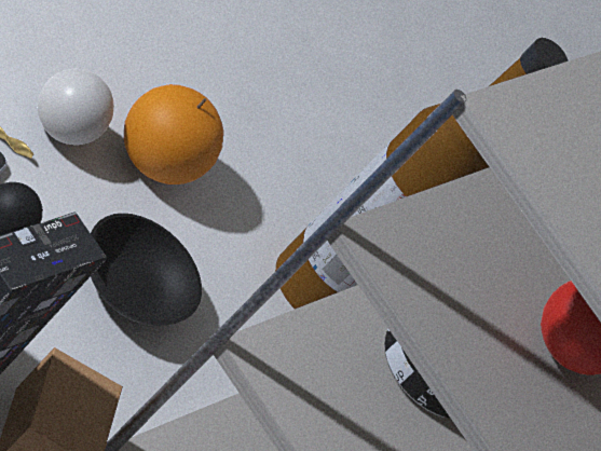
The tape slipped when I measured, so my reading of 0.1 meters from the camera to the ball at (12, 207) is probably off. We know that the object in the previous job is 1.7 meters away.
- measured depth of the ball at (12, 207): 2 meters
